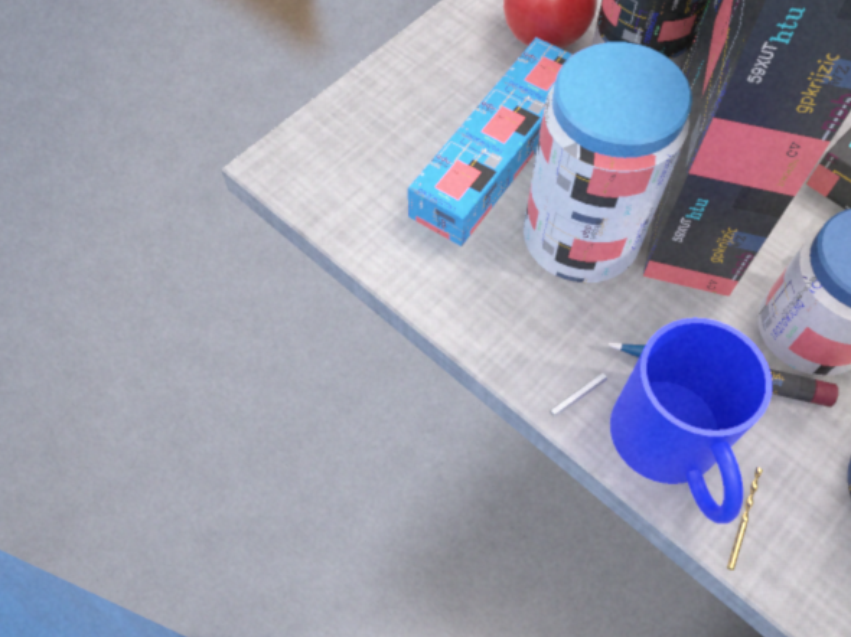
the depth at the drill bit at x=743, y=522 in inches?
~19.1 inches.
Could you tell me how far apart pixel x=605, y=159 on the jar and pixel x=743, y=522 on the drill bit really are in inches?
~9.1 inches.
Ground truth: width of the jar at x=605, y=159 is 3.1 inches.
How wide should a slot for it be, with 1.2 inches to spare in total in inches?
4.3 inches.
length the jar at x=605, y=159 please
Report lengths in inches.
~6.2 inches.
